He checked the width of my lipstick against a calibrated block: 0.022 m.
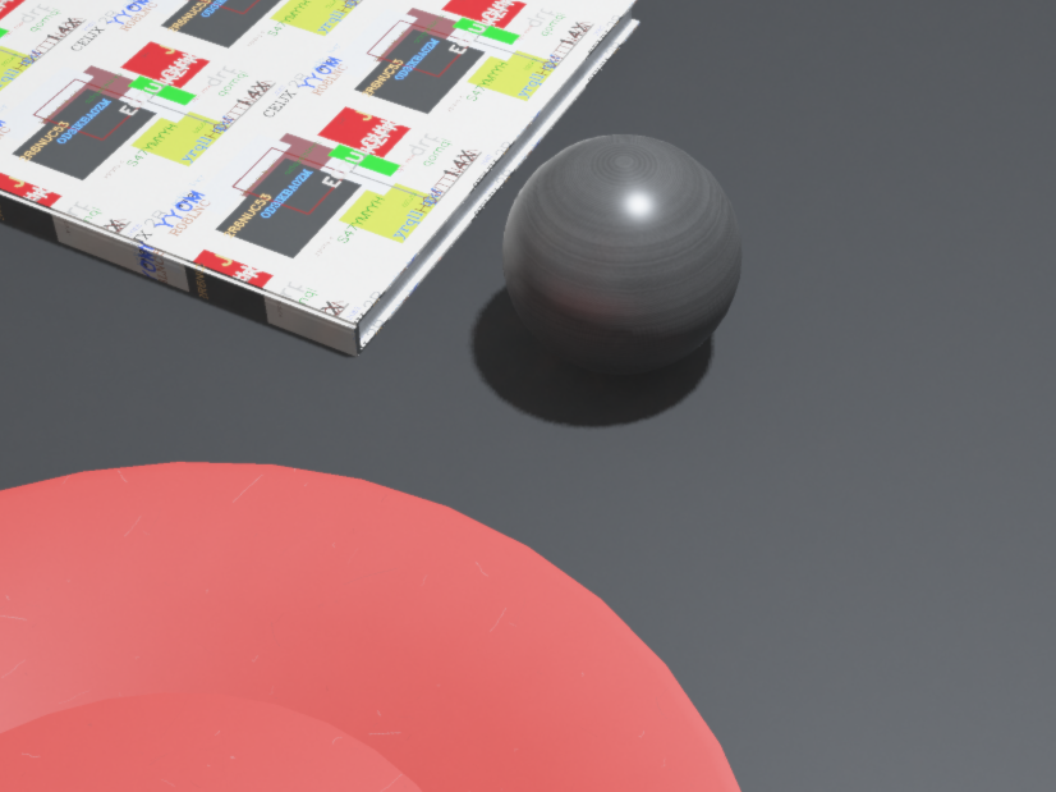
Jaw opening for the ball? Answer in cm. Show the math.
Distance from the camera ≈ 42.7 cm
Endpoints: (503, 254), (740, 254)
Span in the image = 740 − 503 = 237 px
Focal length ≈ 1850 px
True span = distance from the camera × span in the image ÷ focal length = 42.7 × 237 ÷ 1850 = 5.5 cm
